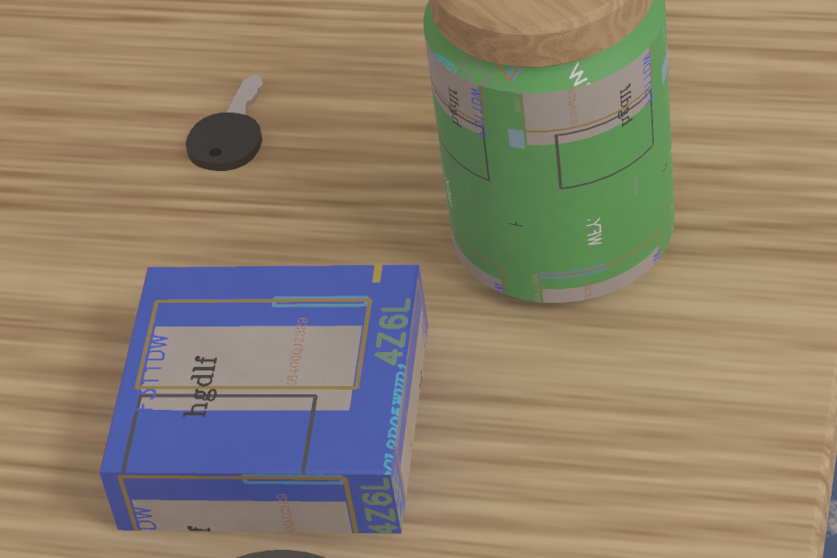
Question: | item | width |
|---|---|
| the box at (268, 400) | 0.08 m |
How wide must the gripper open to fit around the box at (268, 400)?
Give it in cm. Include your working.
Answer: Physical size = 8.0 cm (your figure)
No estimate is needed, so the answer is 8.0 cm.
